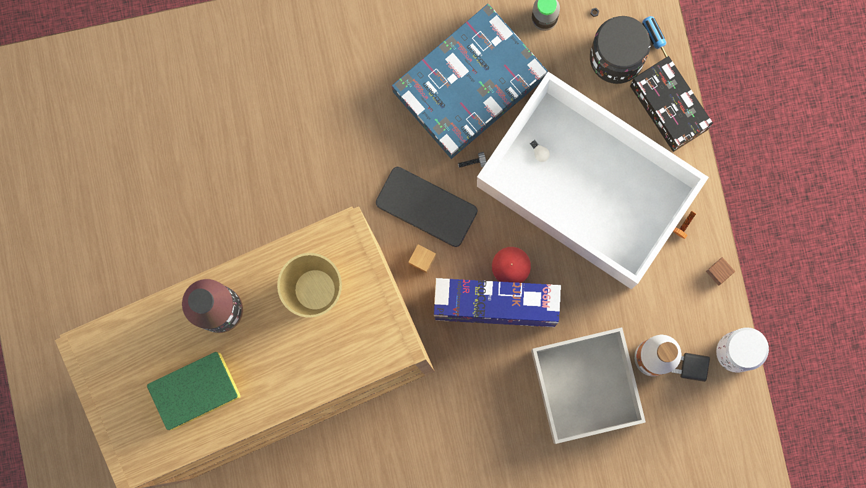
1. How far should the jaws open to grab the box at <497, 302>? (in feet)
about 0.2 ft
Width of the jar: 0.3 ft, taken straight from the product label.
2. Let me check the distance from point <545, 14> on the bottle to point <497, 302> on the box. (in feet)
about 1.6 ft
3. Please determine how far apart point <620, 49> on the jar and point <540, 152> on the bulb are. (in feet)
about 0.7 ft
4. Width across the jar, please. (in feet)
0.3 ft
